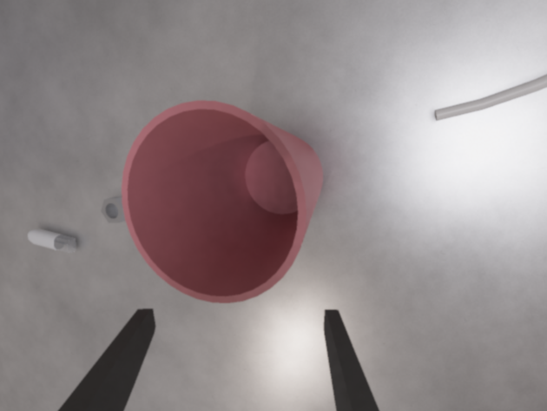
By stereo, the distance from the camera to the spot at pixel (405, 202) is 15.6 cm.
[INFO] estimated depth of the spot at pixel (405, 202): 15.6 cm.
